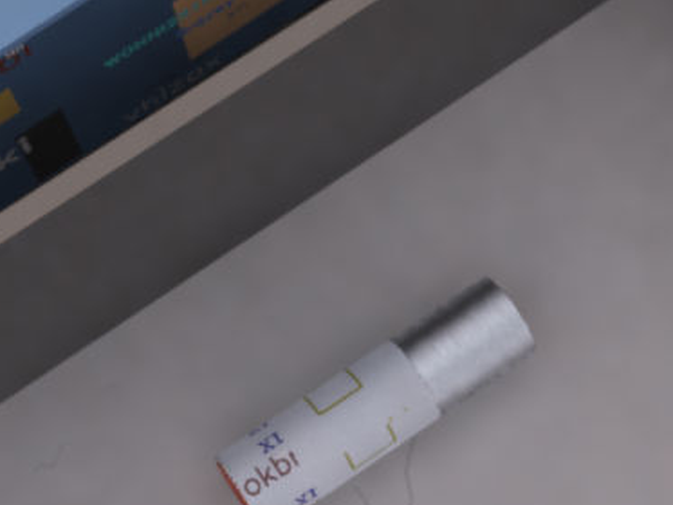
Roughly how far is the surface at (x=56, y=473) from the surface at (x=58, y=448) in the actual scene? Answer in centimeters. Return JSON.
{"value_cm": 0.5}
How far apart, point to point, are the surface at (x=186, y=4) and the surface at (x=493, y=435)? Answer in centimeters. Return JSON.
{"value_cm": 10.5}
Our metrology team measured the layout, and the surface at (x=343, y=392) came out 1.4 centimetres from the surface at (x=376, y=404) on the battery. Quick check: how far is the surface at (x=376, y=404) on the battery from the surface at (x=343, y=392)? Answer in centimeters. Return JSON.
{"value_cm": 1.4}
